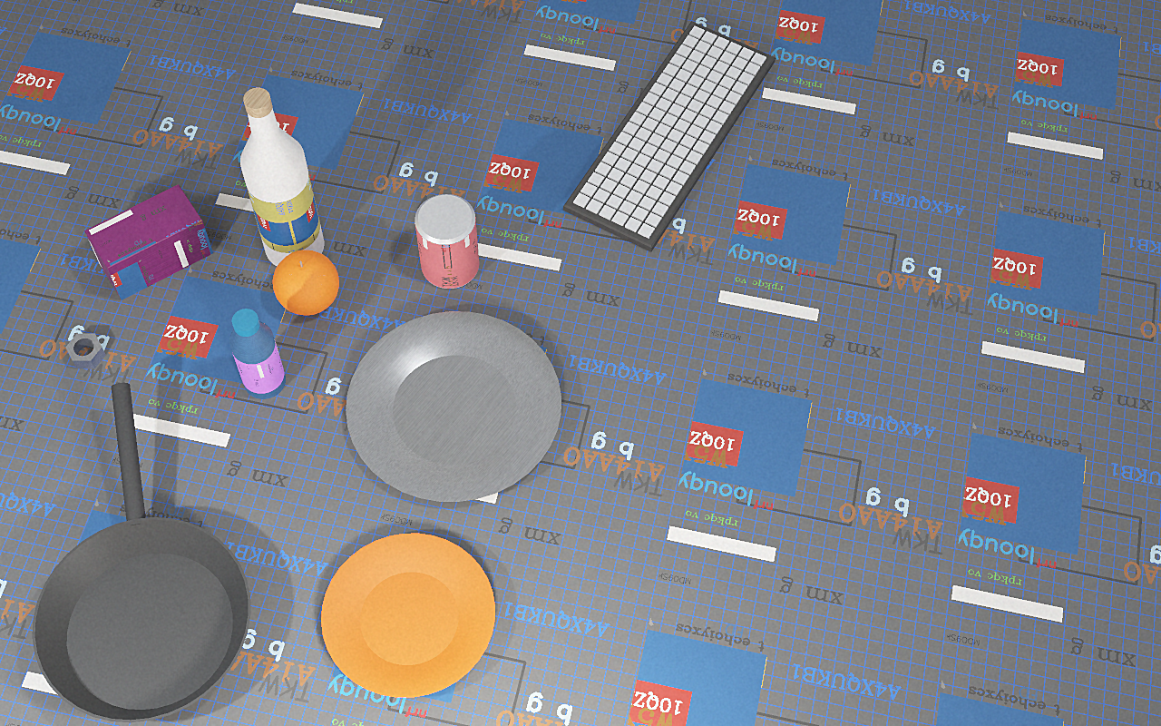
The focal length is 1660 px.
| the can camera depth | 2.01 meters. |
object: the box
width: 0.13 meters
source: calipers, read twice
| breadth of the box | 0.13 meters. |
